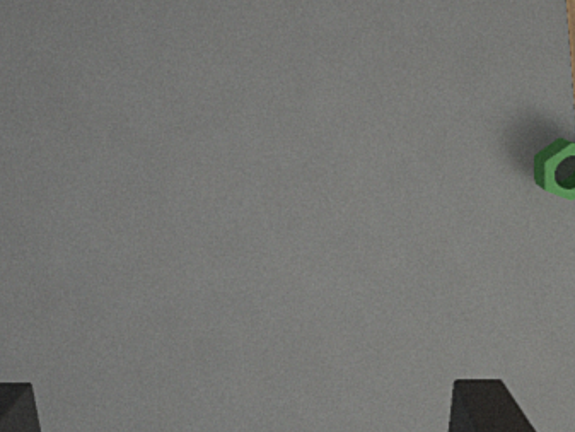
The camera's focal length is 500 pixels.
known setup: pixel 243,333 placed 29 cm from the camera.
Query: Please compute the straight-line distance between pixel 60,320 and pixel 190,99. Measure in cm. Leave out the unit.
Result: 14.7
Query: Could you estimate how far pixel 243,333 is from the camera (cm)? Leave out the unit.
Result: 29
